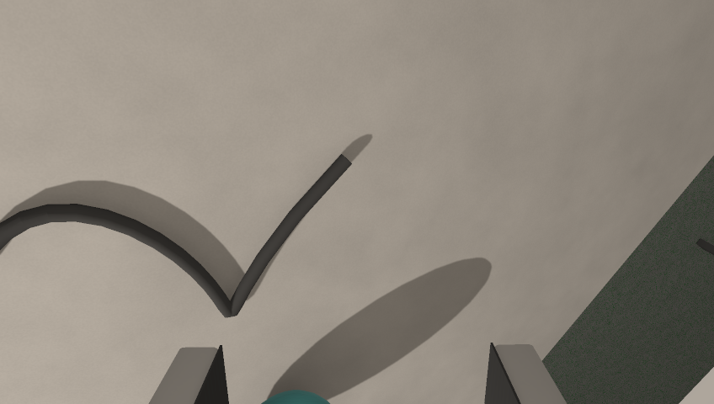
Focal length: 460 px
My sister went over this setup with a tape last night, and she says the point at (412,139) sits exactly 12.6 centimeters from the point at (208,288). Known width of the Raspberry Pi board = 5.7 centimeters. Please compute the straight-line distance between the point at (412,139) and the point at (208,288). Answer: 12.6 centimeters.
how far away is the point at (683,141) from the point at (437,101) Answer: ~23.9 centimeters.
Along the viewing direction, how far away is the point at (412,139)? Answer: ~24.1 centimeters.
